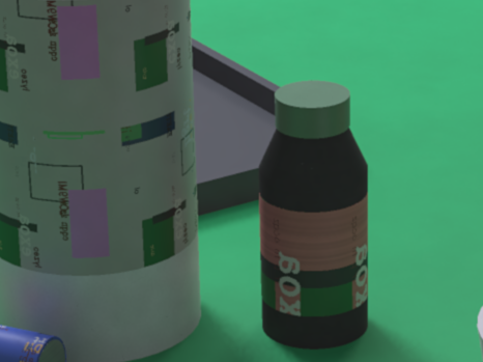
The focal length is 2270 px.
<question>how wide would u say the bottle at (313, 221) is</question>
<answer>approx. 43 millimetres</answer>
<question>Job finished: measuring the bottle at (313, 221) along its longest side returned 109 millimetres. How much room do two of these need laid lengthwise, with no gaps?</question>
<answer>218 millimetres</answer>
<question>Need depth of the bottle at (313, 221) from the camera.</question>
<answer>approx. 900 millimetres</answer>
